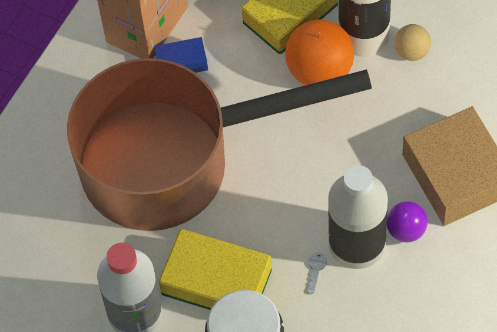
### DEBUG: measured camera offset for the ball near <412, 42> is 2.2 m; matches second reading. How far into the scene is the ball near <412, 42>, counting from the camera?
2.2 m

